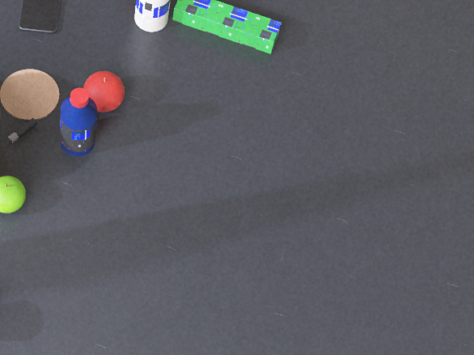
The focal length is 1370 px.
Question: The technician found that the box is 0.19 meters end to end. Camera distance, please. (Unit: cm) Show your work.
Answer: Real size ≈ 19.0 cm (from the question)
Endpoints: (176, 4), (276, 38)
Apparent size = √((276 - 176)² + (38 - 4)²) = 106 px
Distance from the camera = focal length · real size / apparent size = 1370 · 19.0 / 106 = 245.6 cm
